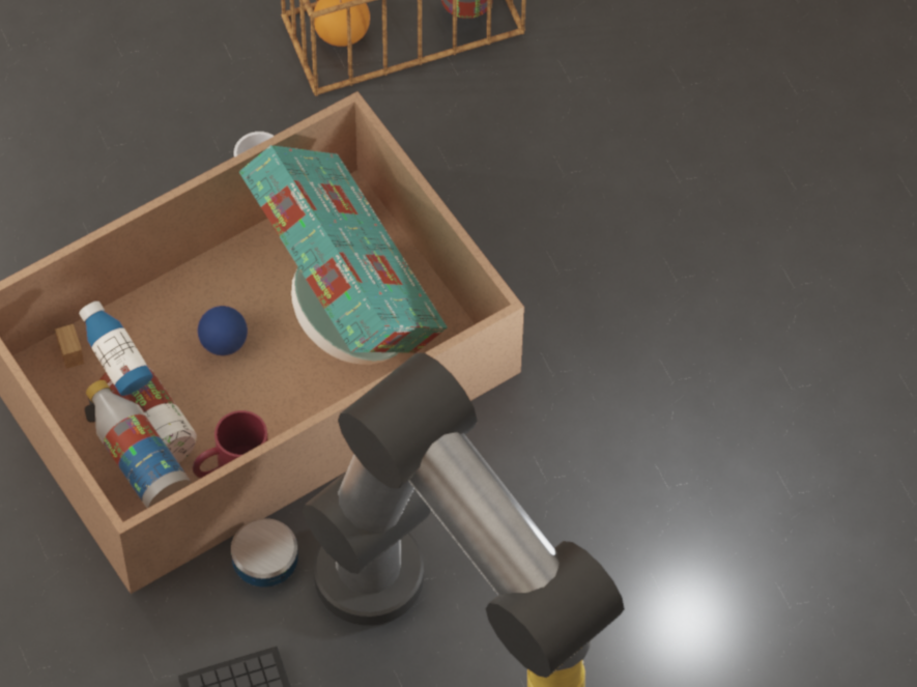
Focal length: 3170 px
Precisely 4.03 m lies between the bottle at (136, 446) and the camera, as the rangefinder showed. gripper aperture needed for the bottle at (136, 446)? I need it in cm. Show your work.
Distance from the camera ≈ 403.0 cm (given)
Edge pixels: (111, 454), (152, 426)
Apparent span = sqrt((152 - 111)^2 + (454 - 426)^2) = 50 px
Real span = distance from the camera * apparent span / focal length = 403.0 * 50 / 3170 = 6.4 cm
